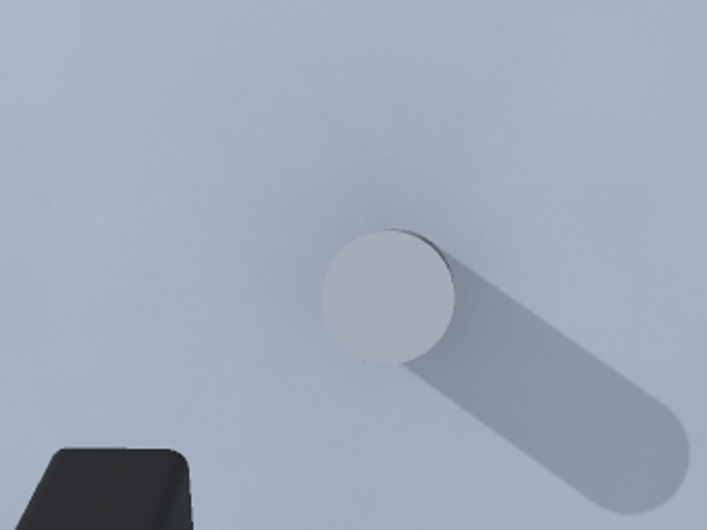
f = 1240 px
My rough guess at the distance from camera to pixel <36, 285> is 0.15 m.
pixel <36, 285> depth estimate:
0.2 m
